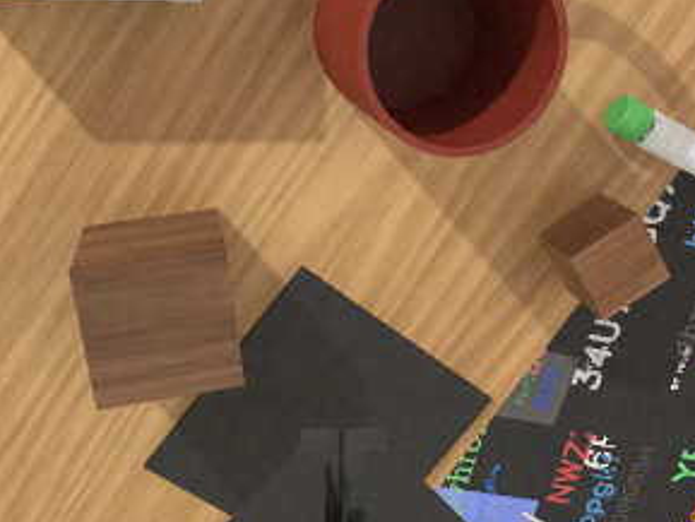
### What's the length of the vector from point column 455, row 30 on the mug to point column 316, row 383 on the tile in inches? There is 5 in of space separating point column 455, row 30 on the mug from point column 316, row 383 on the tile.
5 in

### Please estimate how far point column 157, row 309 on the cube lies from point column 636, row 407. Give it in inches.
Roughly 7.6 in

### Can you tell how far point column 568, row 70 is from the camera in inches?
Roughly 10.9 in

